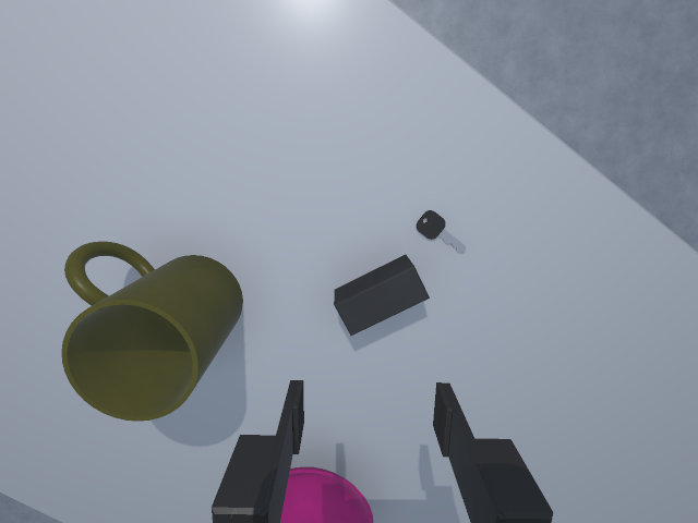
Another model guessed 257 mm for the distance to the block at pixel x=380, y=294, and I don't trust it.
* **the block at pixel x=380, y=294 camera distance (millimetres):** 287
